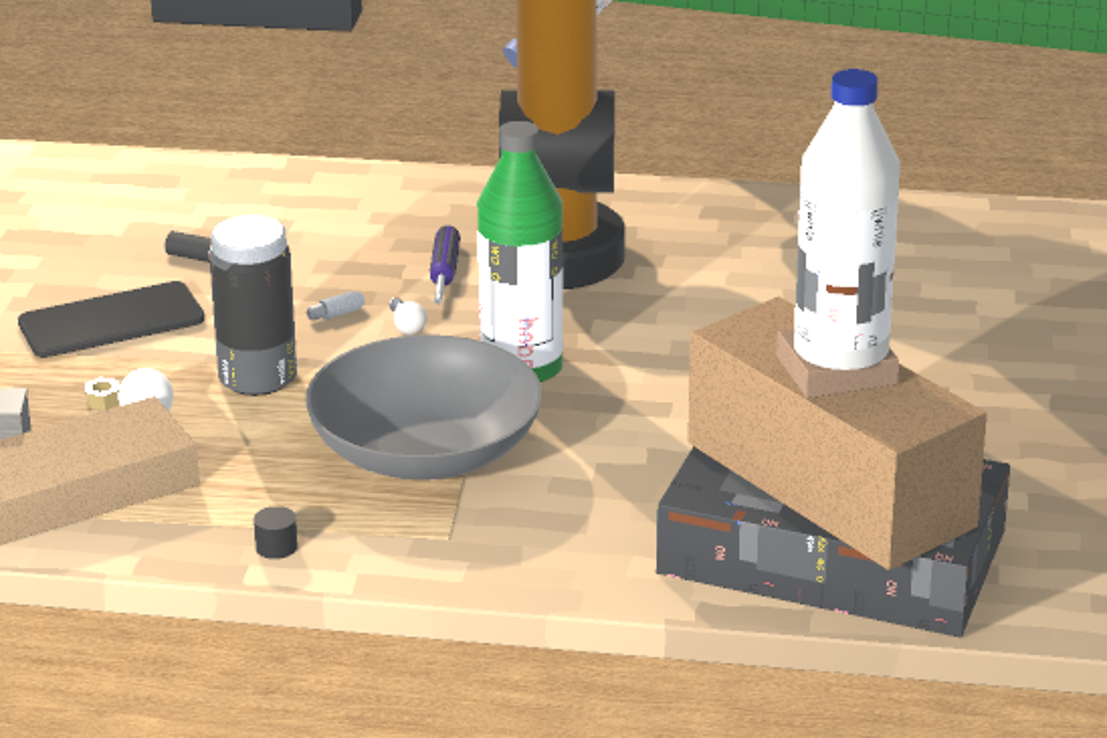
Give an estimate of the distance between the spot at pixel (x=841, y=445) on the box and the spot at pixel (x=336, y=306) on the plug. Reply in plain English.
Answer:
~0.57 metres
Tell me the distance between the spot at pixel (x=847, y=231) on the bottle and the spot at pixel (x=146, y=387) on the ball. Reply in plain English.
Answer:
It comes to 0.6 metres.
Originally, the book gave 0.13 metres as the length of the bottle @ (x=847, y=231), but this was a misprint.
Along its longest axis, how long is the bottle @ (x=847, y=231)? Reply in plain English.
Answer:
Somewhere around 0.21 metres.
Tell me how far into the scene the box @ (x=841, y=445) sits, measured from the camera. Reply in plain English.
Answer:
The box @ (x=841, y=445) sits about 1.83 metres away.
